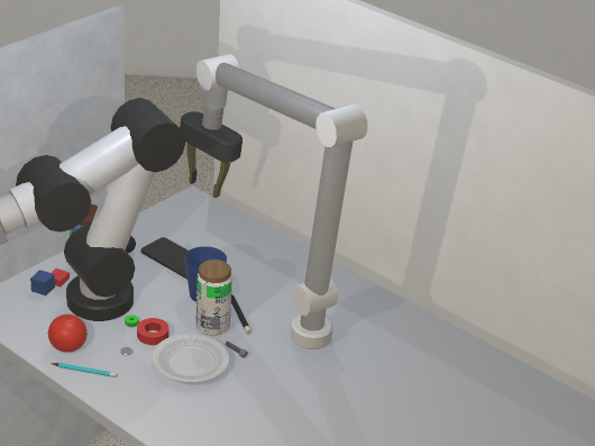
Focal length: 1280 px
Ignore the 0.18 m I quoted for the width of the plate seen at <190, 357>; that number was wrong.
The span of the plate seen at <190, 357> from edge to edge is 0.14 m.
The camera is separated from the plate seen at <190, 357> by 2.41 m.
